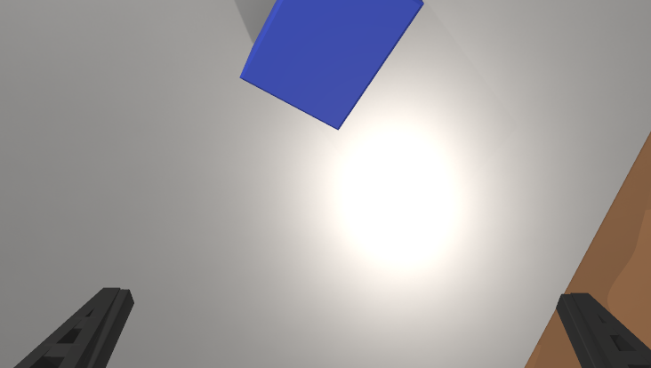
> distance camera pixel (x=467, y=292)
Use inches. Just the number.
11
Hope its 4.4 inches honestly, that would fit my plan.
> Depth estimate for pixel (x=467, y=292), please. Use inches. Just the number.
11
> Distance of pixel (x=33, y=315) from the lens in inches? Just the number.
11.6
